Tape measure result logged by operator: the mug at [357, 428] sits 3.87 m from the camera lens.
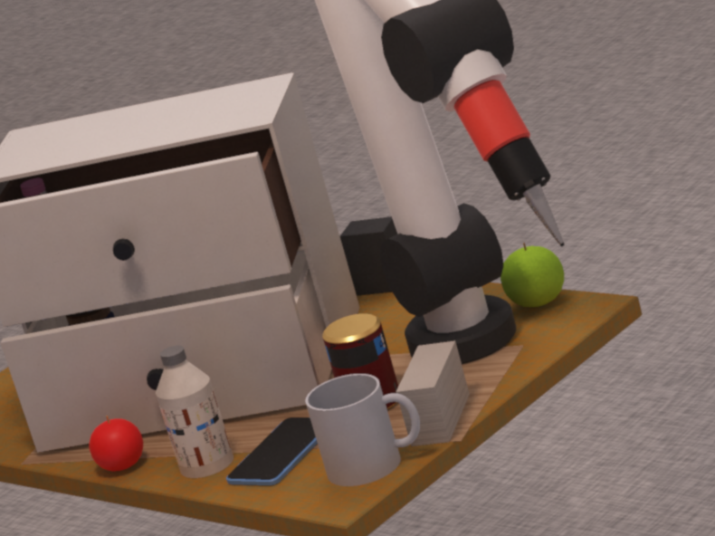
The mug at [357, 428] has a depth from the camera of 3.87 m.
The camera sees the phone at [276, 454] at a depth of 4.05 m.
